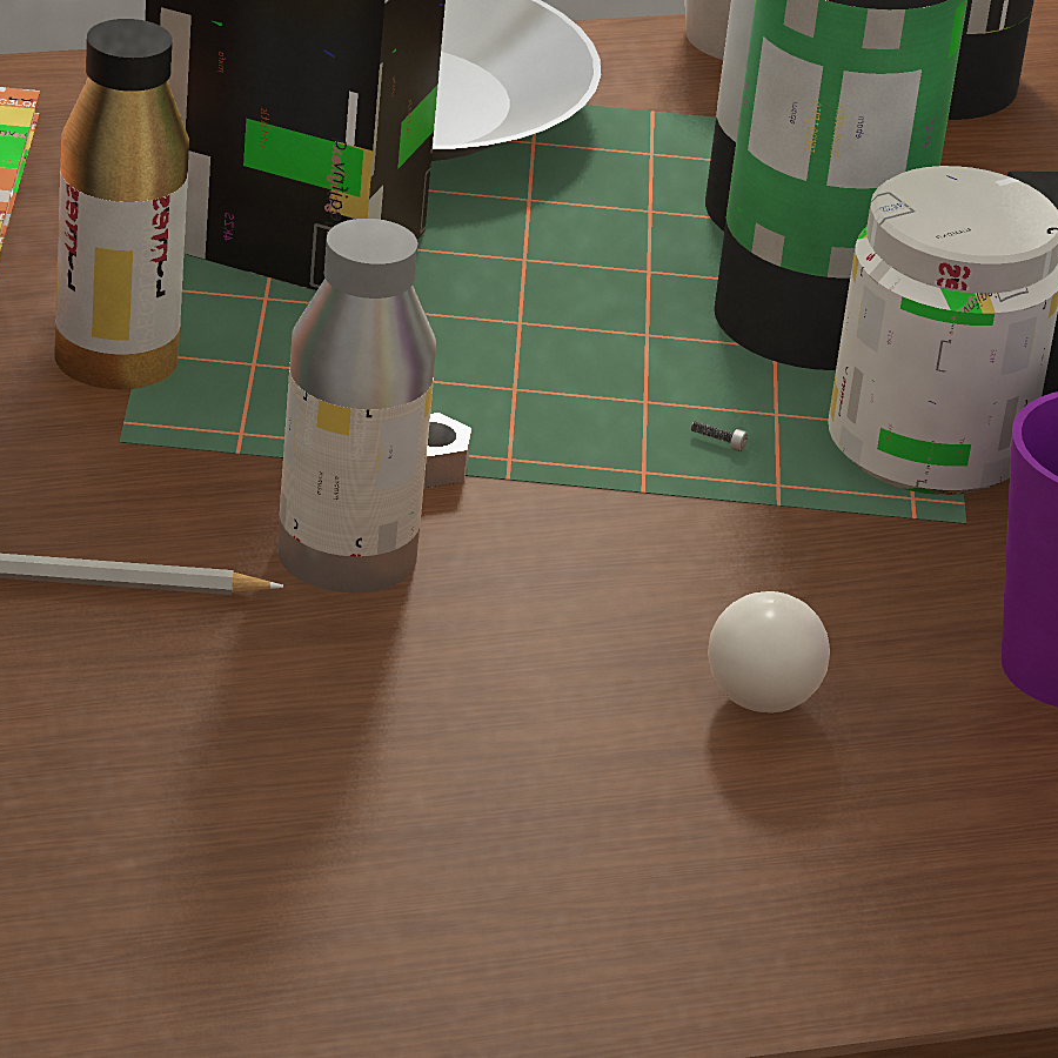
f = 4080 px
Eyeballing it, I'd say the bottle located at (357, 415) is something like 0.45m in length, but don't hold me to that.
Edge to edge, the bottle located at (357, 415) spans 0.05m.
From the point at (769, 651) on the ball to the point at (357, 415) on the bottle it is 0.16m.
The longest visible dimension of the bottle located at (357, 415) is 0.13m.
